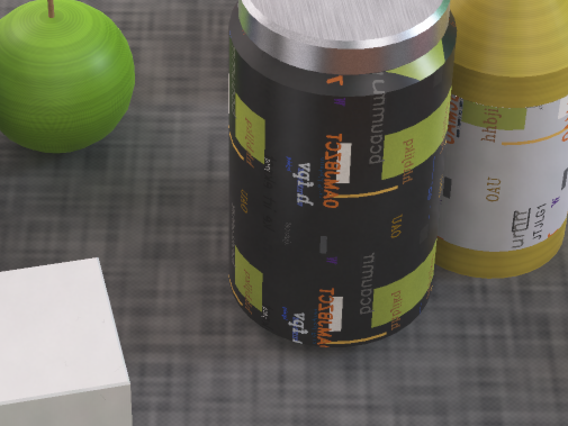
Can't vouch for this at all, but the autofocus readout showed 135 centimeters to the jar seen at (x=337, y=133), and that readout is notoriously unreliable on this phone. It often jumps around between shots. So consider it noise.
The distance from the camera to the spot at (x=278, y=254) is 72.5 centimeters.
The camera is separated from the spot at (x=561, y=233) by 79.8 centimeters.
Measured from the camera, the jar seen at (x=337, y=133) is 67.9 centimeters away.
